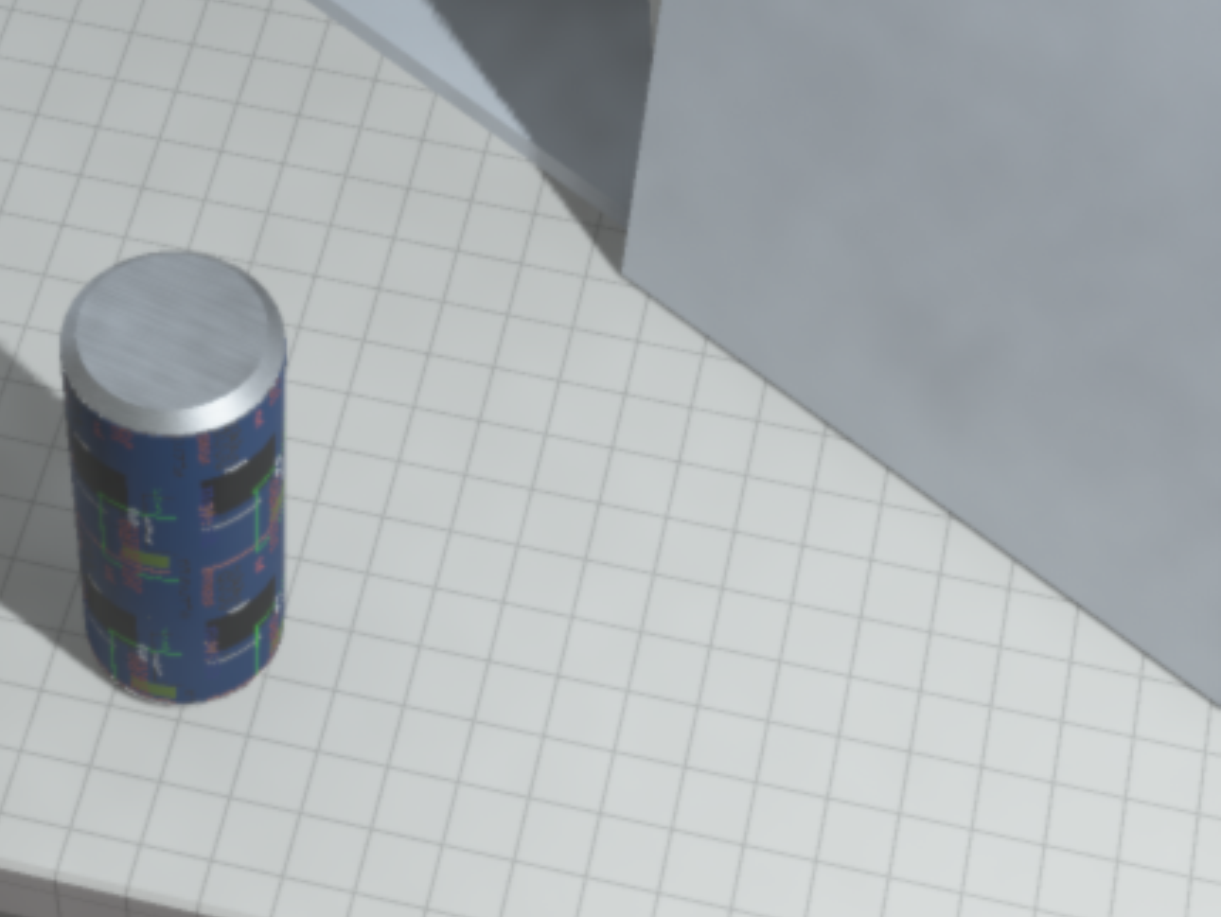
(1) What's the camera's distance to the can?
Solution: 77.2 centimeters
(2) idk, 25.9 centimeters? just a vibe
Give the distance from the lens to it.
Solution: 77.2 centimeters
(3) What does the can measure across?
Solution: 5.1 centimeters
